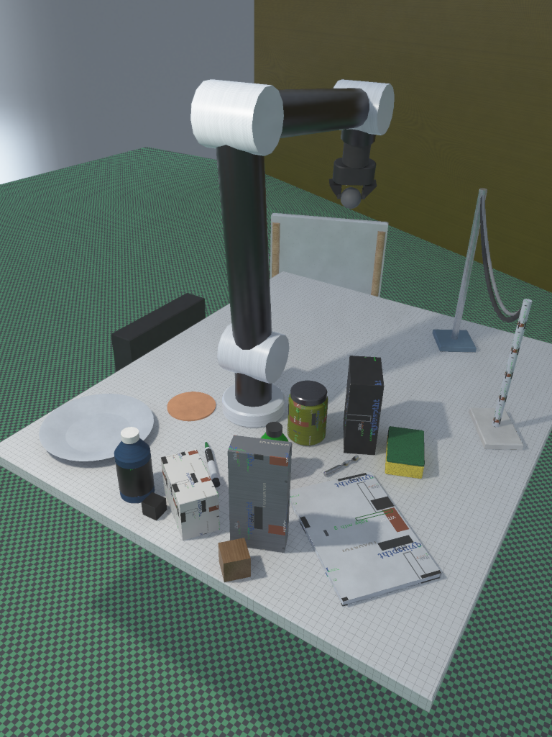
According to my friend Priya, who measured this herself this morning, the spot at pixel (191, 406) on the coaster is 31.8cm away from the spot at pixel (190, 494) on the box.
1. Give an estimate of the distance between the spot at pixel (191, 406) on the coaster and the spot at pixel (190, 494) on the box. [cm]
31.8
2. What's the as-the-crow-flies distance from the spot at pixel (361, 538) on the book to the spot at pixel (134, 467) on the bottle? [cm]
34.8
